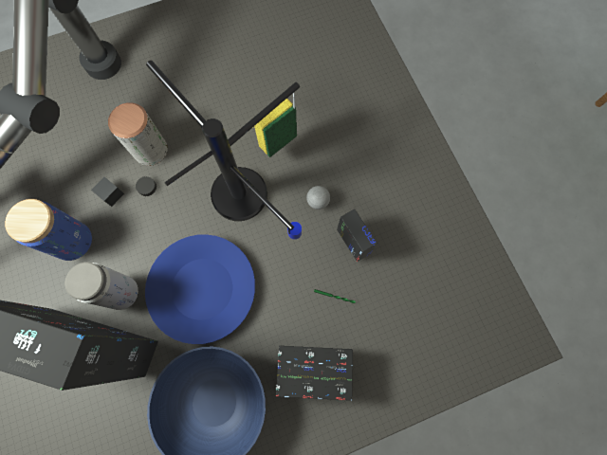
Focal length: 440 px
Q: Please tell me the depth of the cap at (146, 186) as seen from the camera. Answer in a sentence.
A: The cap at (146, 186) has a depth from the camera of 821 millimetres.
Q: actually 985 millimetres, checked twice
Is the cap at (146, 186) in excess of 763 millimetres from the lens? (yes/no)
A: Yes
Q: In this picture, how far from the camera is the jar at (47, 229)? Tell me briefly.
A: The depth of the jar at (47, 229) is 807 millimetres.
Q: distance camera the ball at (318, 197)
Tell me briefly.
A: The ball at (318, 197) is at a depth of 941 millimetres.
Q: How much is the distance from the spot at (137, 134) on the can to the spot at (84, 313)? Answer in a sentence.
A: The direct distance between the spot at (137, 134) on the can and the spot at (84, 313) works out to 390 millimetres.
